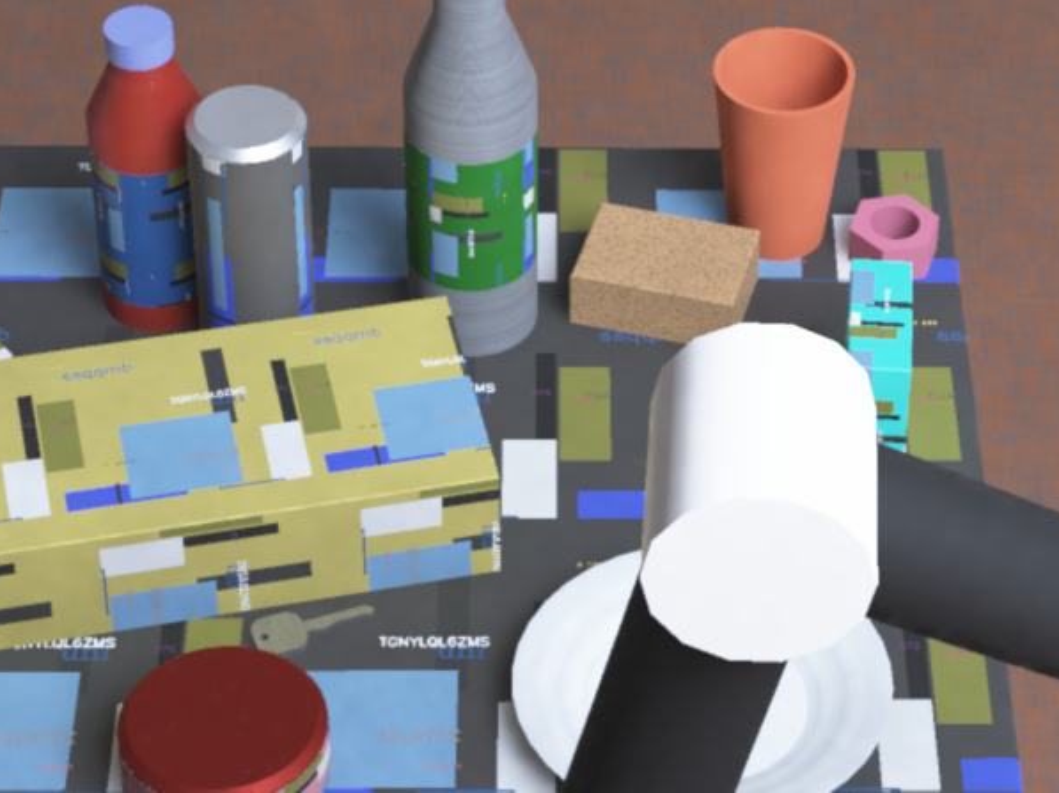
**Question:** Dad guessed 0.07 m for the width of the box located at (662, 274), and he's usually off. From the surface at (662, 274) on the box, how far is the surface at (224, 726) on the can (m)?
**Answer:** 0.34

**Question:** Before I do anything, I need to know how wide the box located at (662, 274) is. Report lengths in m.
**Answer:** 0.08

